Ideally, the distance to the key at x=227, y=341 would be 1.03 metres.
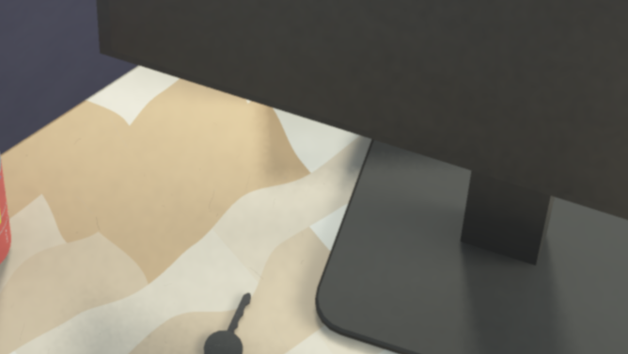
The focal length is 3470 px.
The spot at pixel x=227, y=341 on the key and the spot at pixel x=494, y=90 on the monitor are 0.32 metres apart.
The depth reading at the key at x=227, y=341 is 2.37 metres.
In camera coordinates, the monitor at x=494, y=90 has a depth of 2.16 metres.
